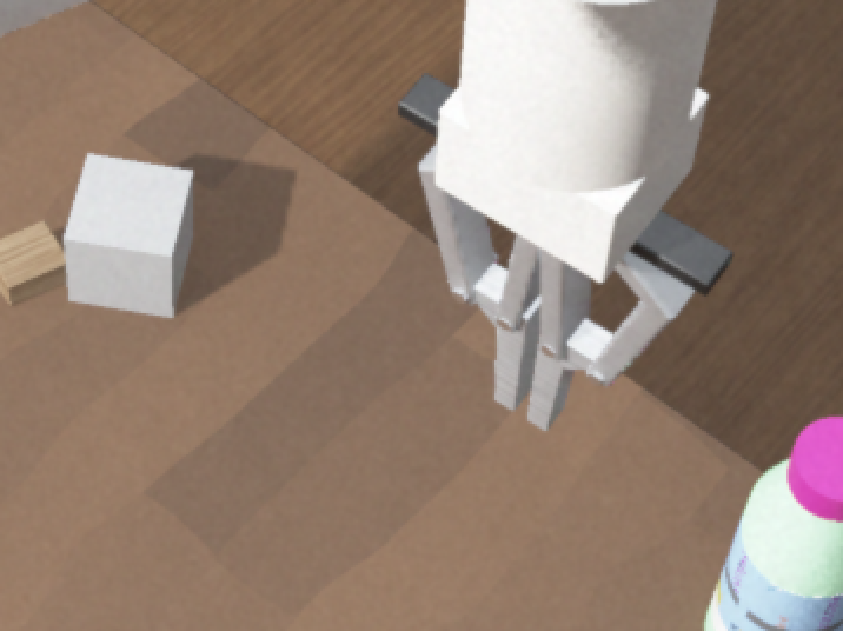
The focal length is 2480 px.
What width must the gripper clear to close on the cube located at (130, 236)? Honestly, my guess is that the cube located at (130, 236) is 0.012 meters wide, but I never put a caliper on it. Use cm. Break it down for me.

Depth ≈ 89.5 cm
Opposite edges: (68, 225), (189, 245)
Size in the image = sqrt((189 - 68)^2 + (245 - 225)^2) = 123 px
Real size = depth * size in the image / focal length = 89.5 * 123 / 2480 = 4.4 cm
